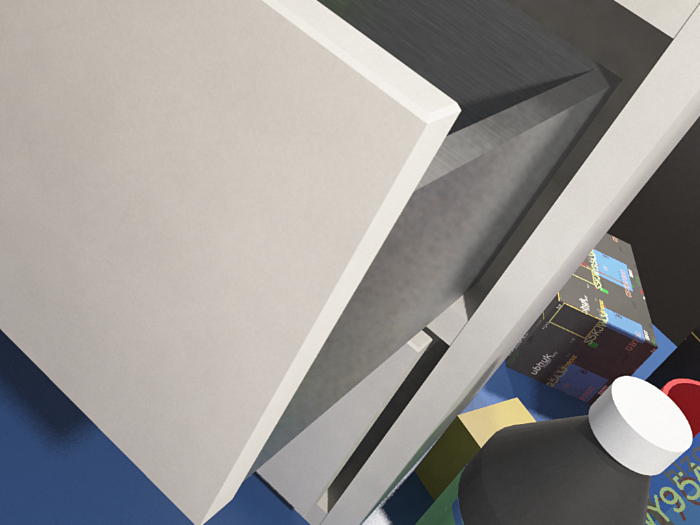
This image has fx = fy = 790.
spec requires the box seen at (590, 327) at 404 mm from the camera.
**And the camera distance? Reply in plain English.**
507 mm.

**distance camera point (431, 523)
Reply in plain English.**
The camera is 302 mm from point (431, 523).

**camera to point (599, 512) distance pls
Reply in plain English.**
About 256 mm from the camera.

